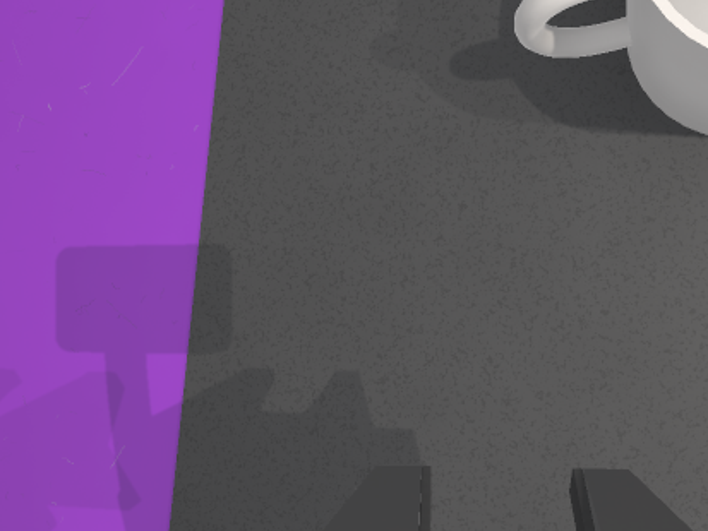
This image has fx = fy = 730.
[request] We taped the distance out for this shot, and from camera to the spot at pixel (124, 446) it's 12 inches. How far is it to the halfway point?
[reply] 6 inches
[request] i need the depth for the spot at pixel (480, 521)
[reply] 9.9 inches
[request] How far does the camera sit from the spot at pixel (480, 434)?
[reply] 10 inches
